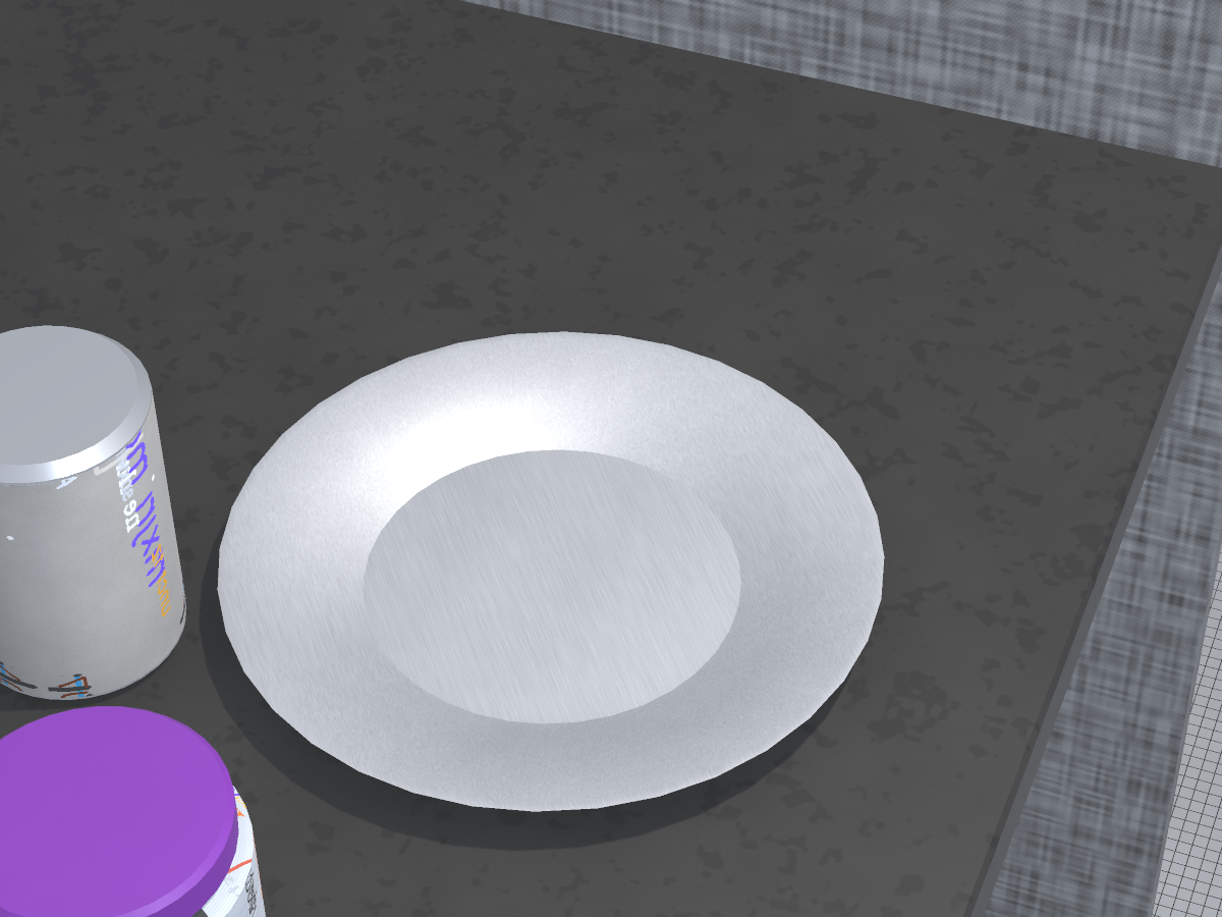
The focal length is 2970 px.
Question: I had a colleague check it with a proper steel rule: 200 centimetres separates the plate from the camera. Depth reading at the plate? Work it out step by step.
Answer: Depth ≈ 200.0 cm, as given
There's nothing to calculate: the depth is 200.0 cm.
